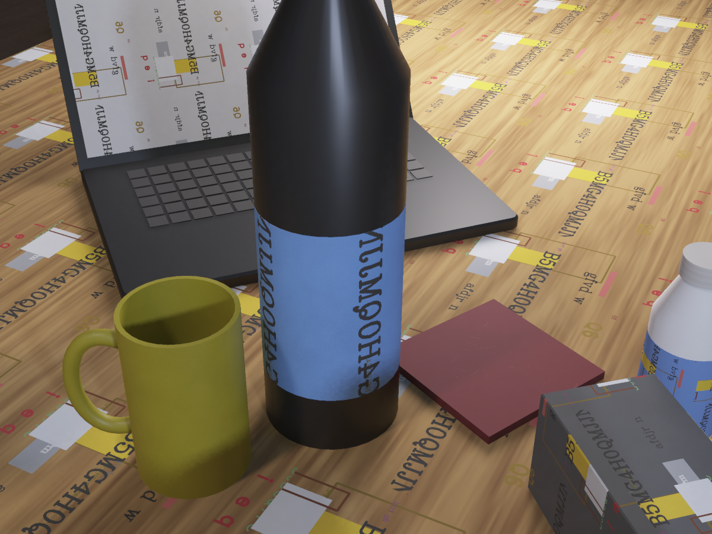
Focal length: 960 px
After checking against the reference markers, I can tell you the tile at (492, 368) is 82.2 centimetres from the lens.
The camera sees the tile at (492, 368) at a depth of 82.2 centimetres.
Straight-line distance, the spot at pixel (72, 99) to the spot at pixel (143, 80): 8.5 centimetres.
